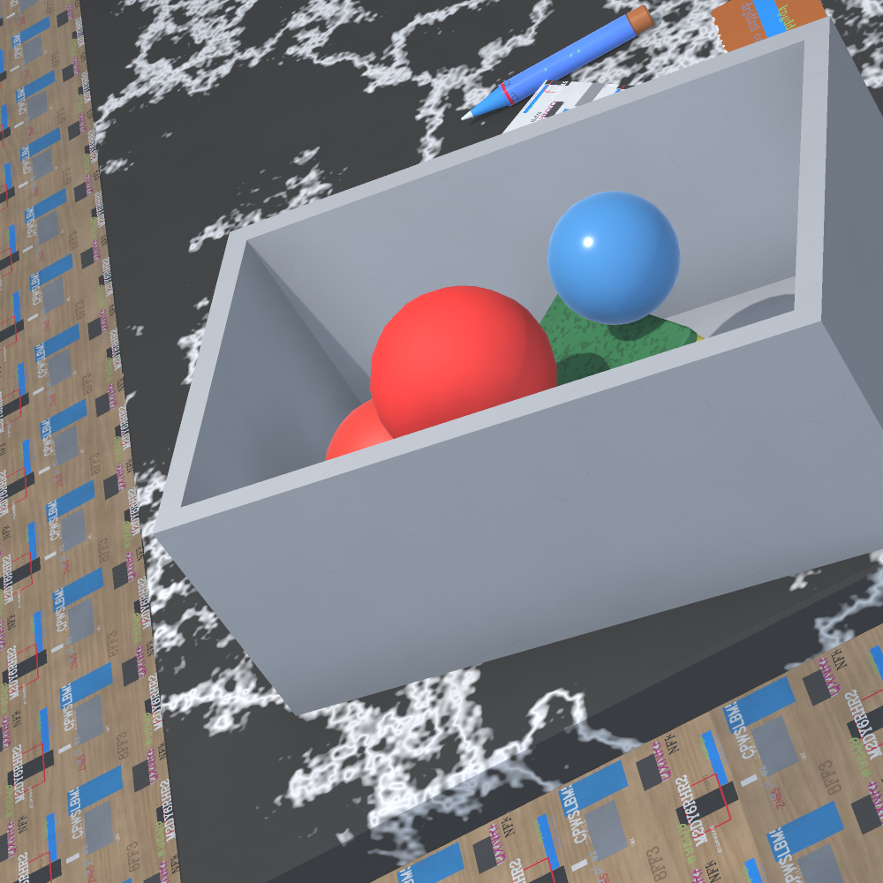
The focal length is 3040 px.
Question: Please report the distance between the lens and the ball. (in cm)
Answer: Maybe 127 cm.

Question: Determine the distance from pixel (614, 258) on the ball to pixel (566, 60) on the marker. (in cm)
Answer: I'd say 35 cm.

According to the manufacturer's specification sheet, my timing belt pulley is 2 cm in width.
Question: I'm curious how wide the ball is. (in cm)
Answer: 6 cm

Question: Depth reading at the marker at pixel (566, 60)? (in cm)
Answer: That's 159 cm.

